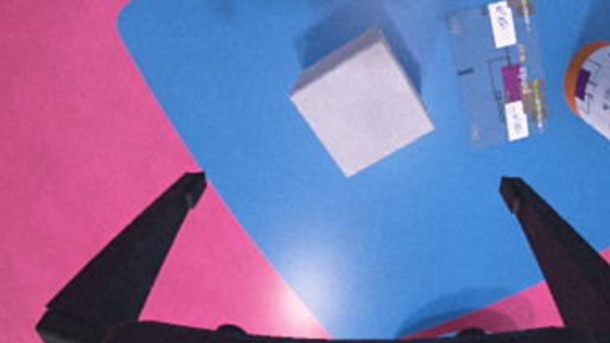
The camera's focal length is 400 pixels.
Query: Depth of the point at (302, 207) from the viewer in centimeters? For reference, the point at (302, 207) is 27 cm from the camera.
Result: It's 27 cm away.
